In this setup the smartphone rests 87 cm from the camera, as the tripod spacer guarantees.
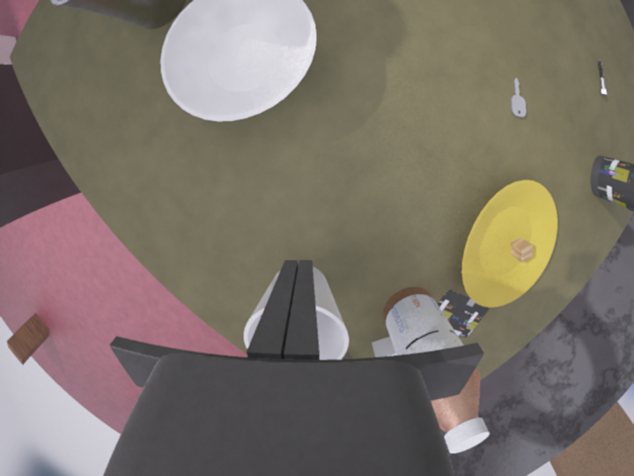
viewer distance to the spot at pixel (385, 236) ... 23.1 cm
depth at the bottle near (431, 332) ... 18.7 cm
